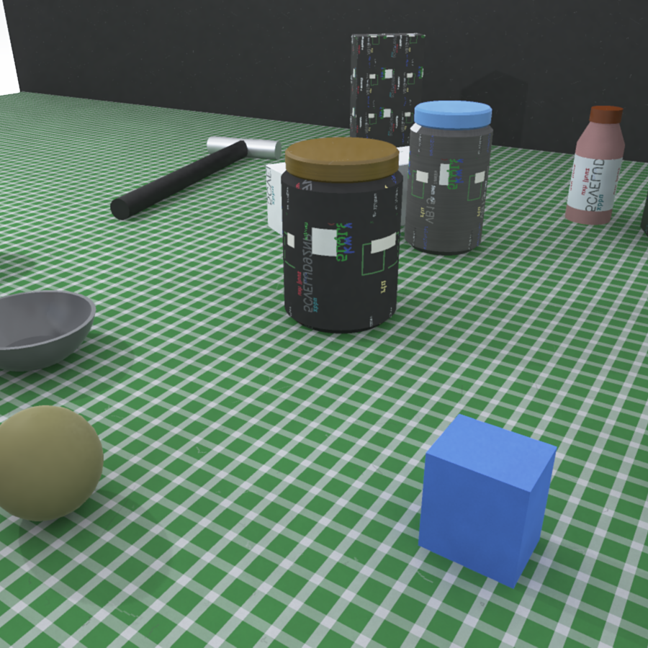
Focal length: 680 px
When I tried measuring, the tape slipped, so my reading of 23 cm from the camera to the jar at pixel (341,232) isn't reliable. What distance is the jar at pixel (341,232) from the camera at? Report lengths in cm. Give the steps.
Real size ≈ 14.5 cm
Edge pixels: (342, 137), (342, 333)
Size in the image = 333 - 137 = 196 px
Distance = focal length × real size / size in the image = 680 × 14.5 / 196 = 50.3 cm
